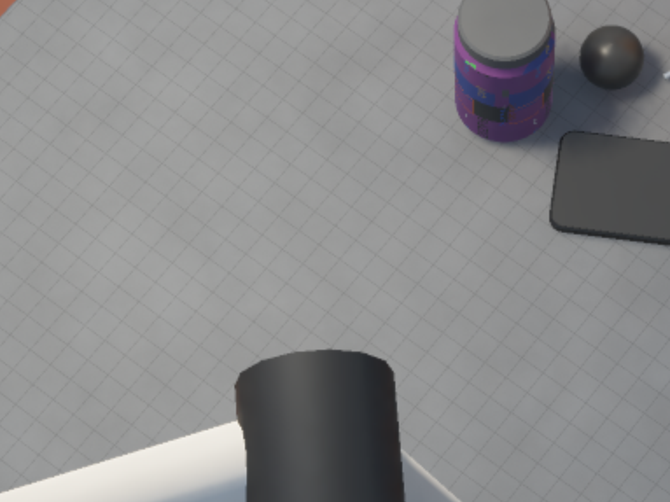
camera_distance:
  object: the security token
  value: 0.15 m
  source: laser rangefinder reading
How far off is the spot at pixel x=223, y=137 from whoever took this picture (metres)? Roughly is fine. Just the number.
2
